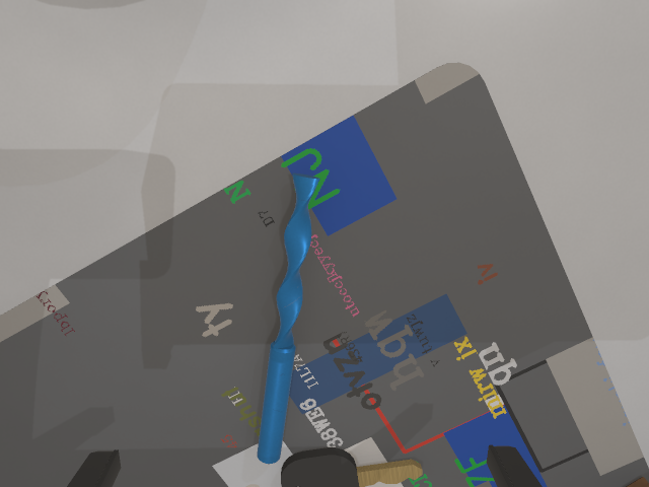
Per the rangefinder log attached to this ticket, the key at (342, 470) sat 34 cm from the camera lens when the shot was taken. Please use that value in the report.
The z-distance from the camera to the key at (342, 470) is 34 cm.
